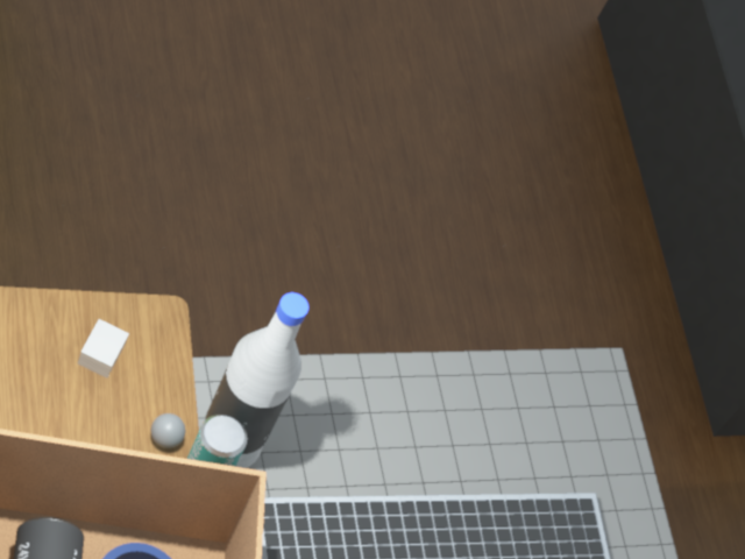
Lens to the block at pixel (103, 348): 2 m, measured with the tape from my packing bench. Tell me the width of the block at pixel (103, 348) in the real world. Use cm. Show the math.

Depth = 200.0 cm (as stated)
Opposite edges: (87, 340), (118, 356)
Size in pixels = √((118 − 87)² + (356 − 340)²) = 35 px
Focal length ≈ 2090 px
Physical size = depth × size in pixels ÷ focal length = 200.0 × 35 ÷ 2090 = 3.3 cm
